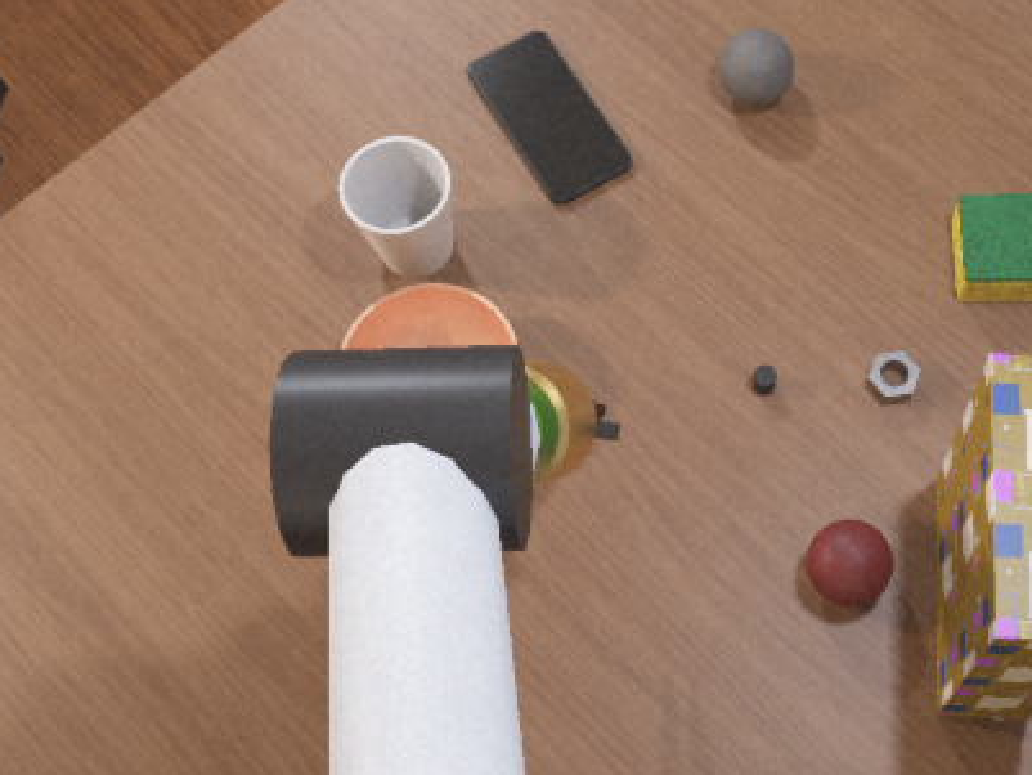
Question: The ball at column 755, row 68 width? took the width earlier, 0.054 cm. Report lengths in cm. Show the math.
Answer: 0.054 cm can't be right, so I'll go by the picture.
Depth ≈ 111.1 cm
Endpoints: (719, 66), (793, 66)
Apparent size = 793 − 719 = 74 px
Focal length ≈ 1520 px
Actual size = depth × apparent size / focal length = 111.1 × 74 / 1520 = 5.4 cm
